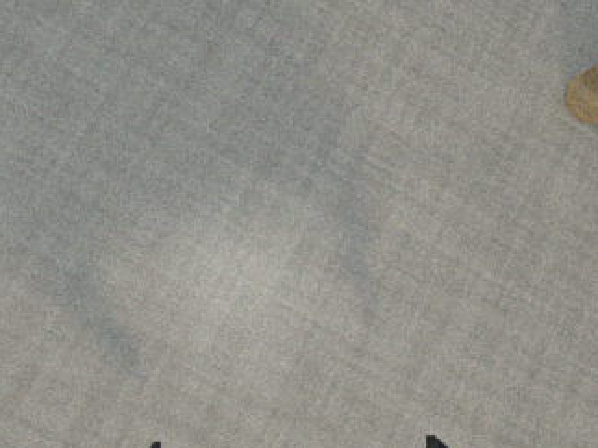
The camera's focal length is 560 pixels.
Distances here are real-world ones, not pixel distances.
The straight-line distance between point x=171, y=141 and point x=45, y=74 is 1.9 inches.
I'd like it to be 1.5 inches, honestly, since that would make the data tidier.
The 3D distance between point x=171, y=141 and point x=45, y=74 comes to 1.9 inches.
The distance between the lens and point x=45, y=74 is 7.3 inches.
